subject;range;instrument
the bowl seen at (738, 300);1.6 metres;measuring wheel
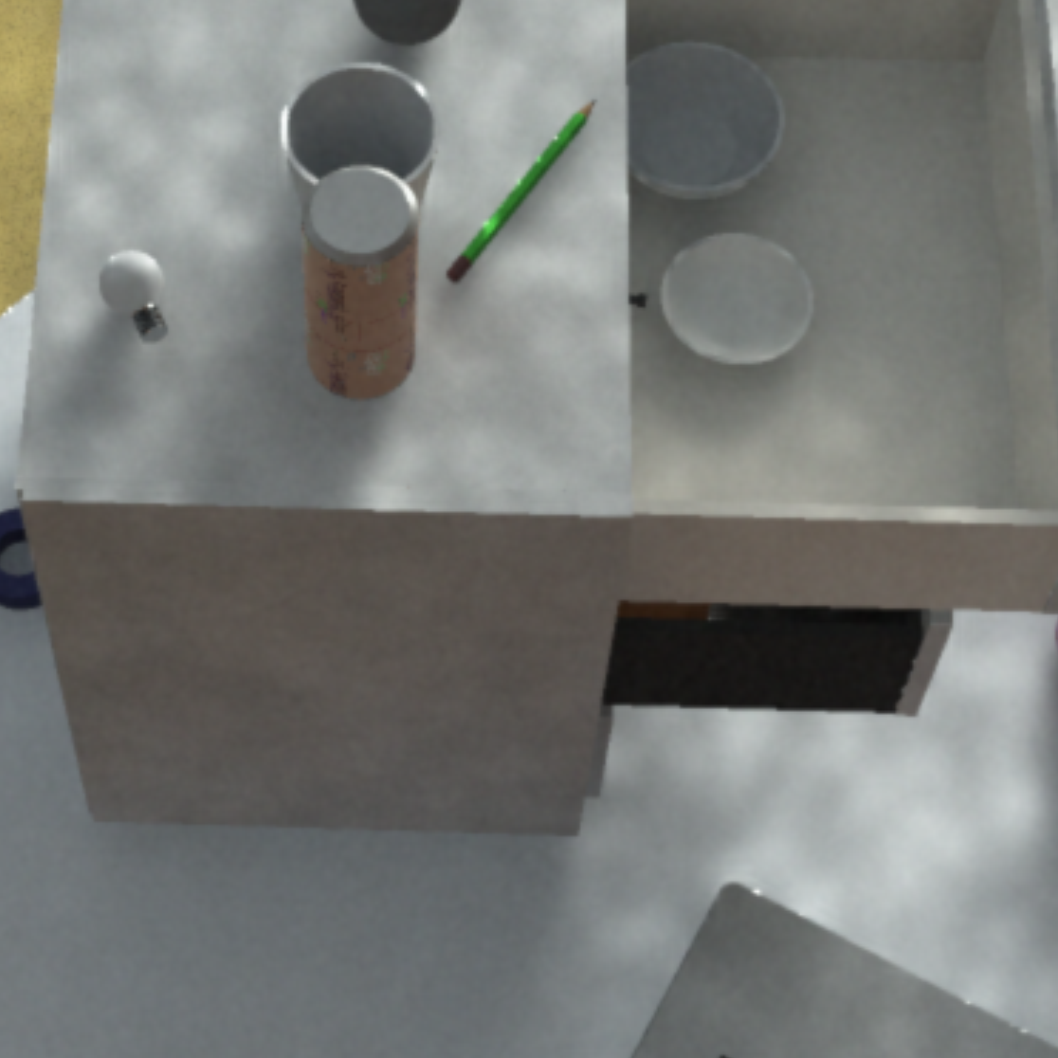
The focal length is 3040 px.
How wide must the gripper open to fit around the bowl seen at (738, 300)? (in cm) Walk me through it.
Distance from the camera = 160.0 cm (from the question)
Edges: (661, 298), (811, 298)
Apparent span = 811 − 661 = 150 px
True span = distance from the camera × apparent span / focal length = 160.0 × 150 / 3040 = 7.9 cm
